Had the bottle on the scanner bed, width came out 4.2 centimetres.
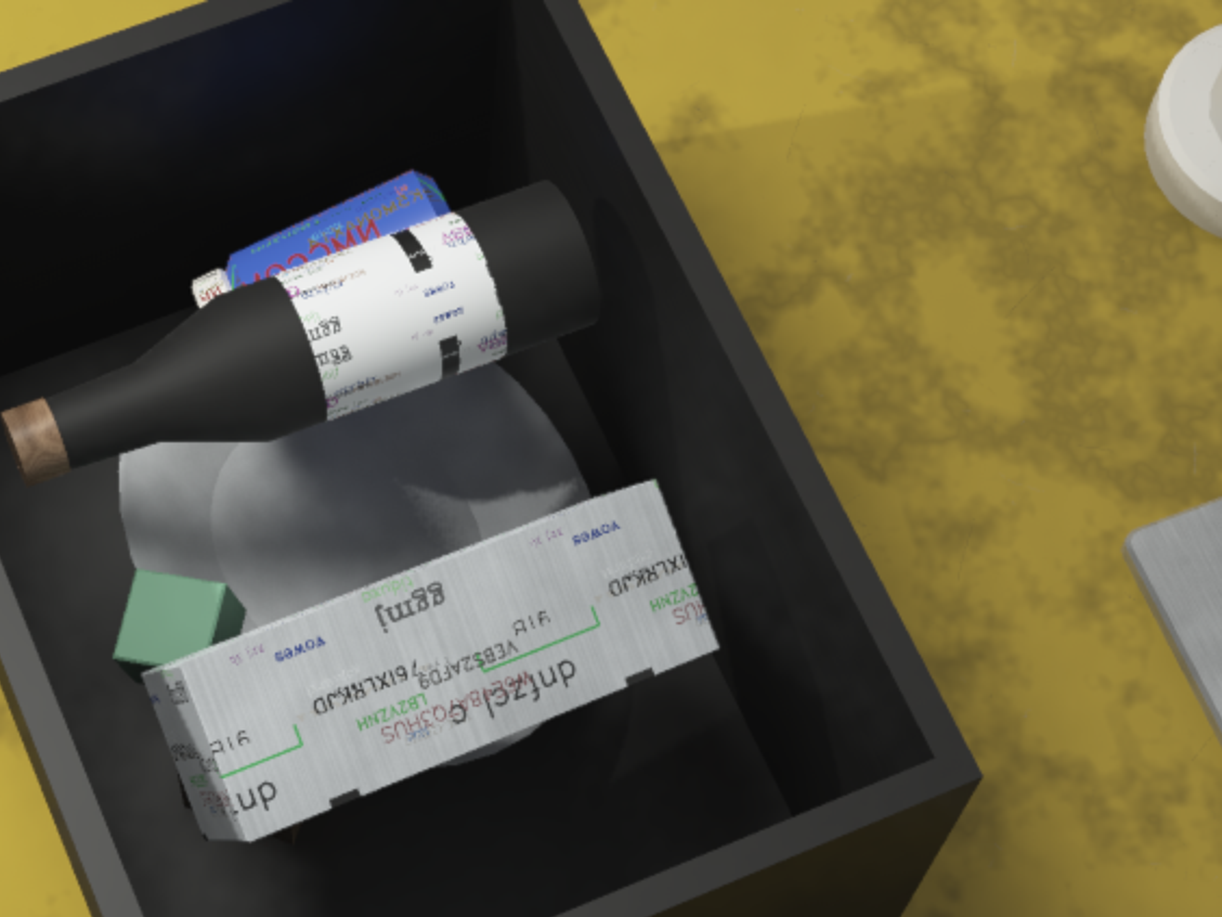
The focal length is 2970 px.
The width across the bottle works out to 4.2 centimetres.
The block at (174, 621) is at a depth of 82.9 centimetres.
